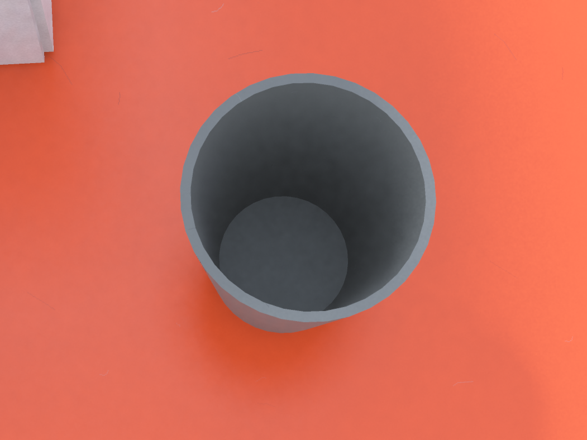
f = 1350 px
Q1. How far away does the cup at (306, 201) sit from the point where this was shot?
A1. The cup at (306, 201) sits about 48.2 cm away.

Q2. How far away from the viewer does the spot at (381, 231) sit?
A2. It's about 43.6 cm away.

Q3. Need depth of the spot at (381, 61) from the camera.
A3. 50.1 cm or so.

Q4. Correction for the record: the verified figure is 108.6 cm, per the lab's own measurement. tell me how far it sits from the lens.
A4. 108.6 cm.

